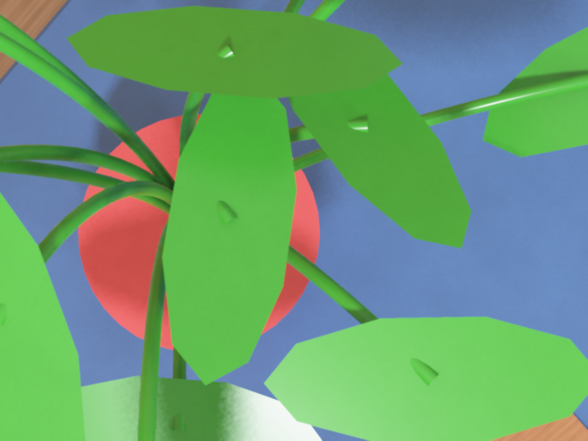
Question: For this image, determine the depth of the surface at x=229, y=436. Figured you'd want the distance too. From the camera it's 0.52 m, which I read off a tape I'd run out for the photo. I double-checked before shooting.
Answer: 0.52 m.

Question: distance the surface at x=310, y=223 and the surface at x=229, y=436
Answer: Approximately 0.13 m.

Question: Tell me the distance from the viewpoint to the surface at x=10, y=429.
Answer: Approximately 0.4 m.

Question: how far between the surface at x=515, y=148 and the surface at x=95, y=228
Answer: Approximately 0.17 m.

